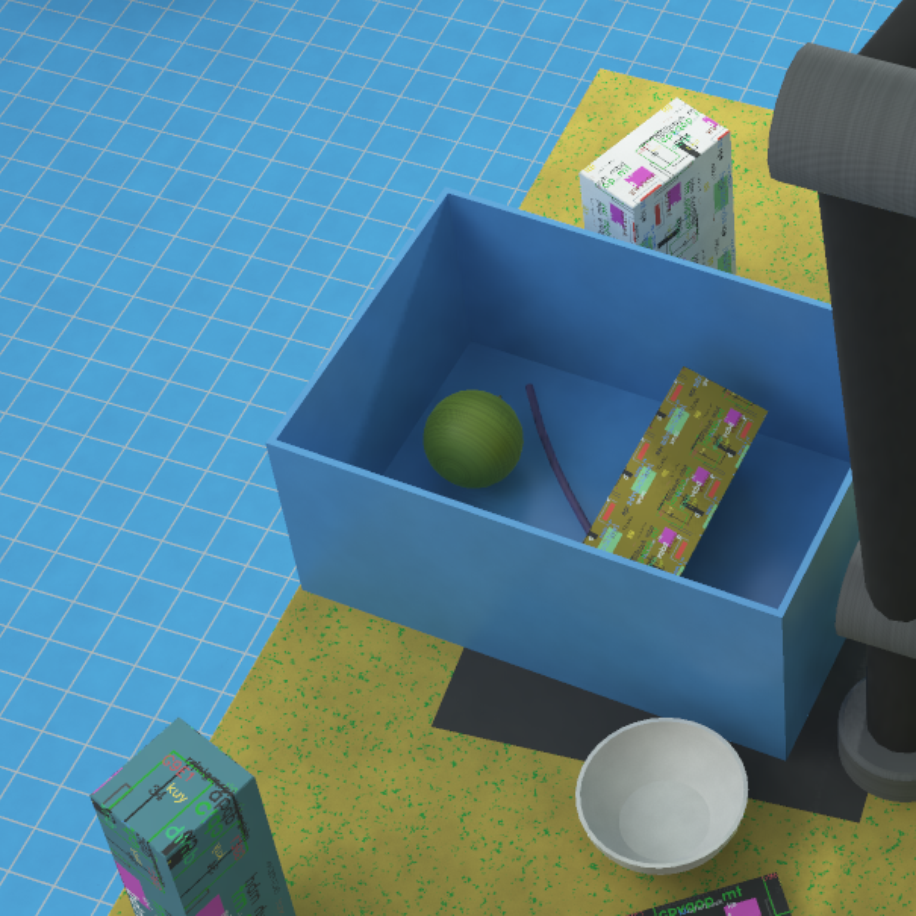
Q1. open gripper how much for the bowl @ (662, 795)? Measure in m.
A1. 0.11 metres

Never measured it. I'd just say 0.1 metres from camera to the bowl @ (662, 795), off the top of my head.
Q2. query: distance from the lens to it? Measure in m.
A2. 1.85 metres

